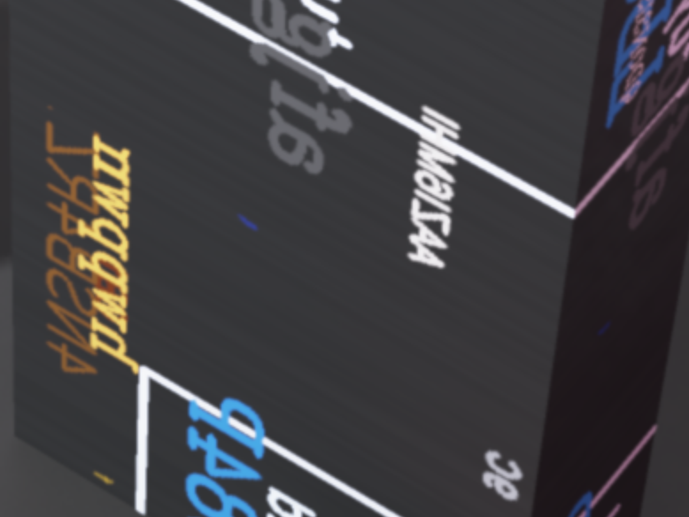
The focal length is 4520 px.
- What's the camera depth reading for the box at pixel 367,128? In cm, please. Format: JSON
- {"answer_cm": 59.3}
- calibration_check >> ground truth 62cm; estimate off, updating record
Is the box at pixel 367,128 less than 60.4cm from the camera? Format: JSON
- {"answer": false}
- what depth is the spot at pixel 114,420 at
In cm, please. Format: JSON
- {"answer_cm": 71.2}
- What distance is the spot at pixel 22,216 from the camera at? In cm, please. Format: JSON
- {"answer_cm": 68.9}
